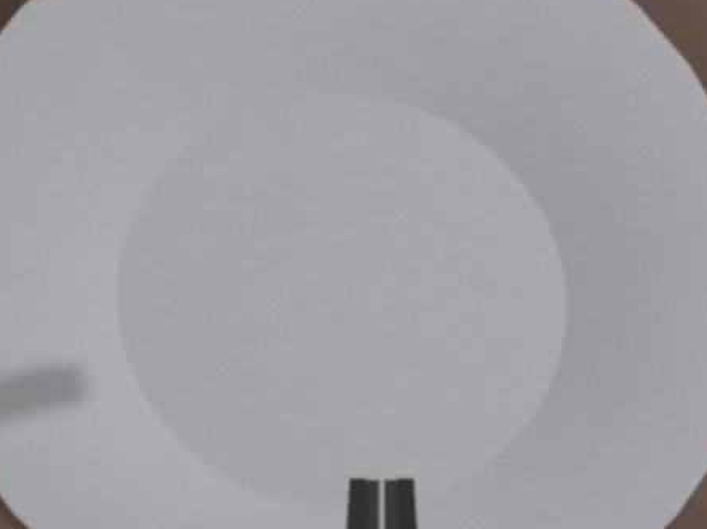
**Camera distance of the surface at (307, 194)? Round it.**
7 inches from the camera.

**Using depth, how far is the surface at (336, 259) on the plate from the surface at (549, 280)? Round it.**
Just about 2 inches.

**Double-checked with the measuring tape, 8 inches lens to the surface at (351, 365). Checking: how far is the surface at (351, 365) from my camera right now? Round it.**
The answer is 8 inches.

